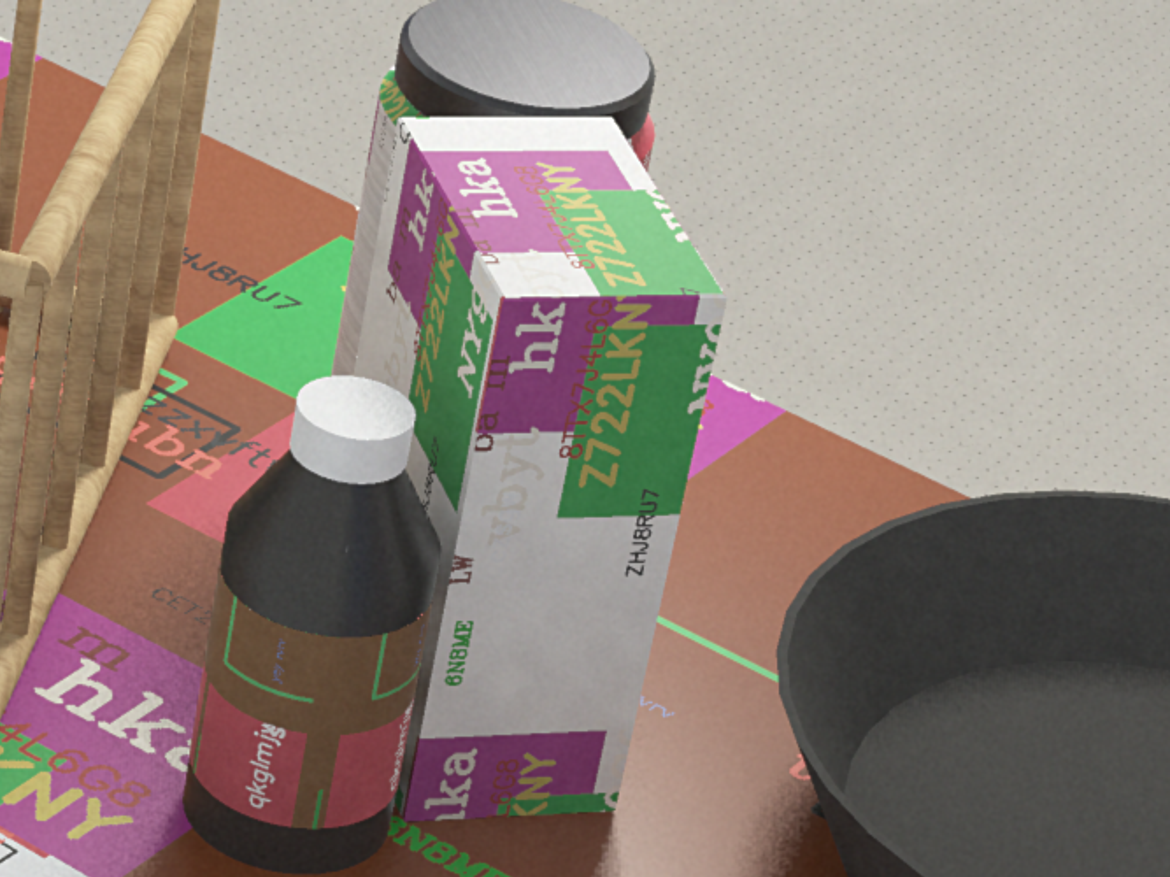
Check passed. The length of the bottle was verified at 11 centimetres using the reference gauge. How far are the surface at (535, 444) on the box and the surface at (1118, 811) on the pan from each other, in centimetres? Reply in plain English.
The segment joining the surface at (535, 444) on the box and the surface at (1118, 811) on the pan has a length of 18 centimetres.
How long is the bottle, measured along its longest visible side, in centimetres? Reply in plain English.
The overall length of the bottle works out to 11 centimetres.
